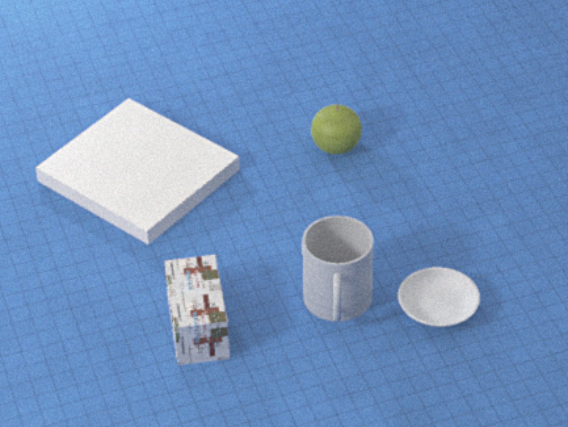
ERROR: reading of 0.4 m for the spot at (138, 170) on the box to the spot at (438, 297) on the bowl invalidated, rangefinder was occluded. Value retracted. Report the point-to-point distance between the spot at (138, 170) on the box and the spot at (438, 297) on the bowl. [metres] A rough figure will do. 0.5 m.
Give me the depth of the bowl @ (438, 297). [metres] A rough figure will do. 2.3 m.
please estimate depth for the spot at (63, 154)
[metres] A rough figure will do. 2.5 m.
